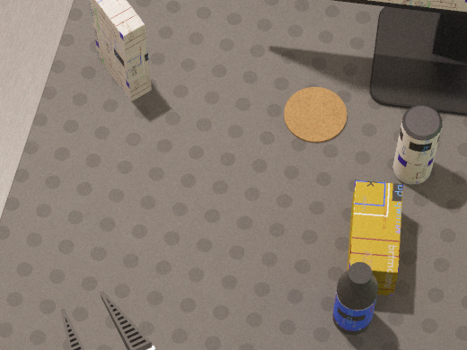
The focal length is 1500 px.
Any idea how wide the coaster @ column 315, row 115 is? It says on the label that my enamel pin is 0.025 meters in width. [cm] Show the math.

Distance from the camera ≈ 212.2 cm
Edges: (284, 114), (346, 114)
Size in the image = 346 - 284 = 62 px
Actual size = distance from the camera · size in the image / focal length = 212.2 · 62 / 1500 = 8.8 cm
